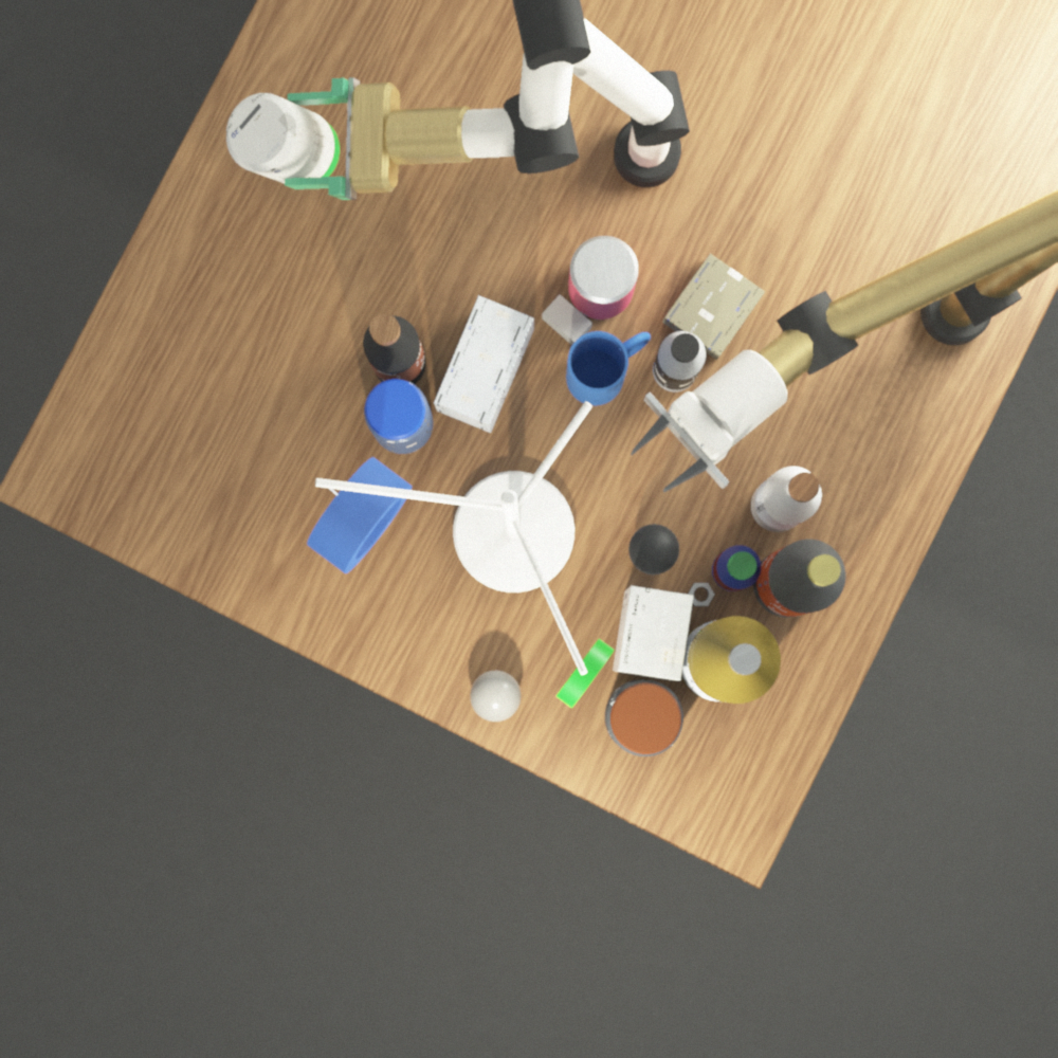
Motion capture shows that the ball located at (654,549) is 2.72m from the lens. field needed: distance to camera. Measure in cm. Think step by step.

Depth ≈ 272.0 cm, as given
So the depth is 272.0 cm.
